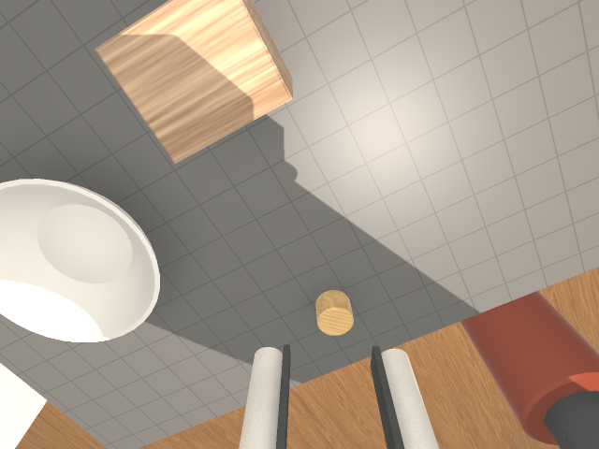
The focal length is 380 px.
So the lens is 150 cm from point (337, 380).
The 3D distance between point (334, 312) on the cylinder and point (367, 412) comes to 155 cm.
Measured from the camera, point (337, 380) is 150 cm away.
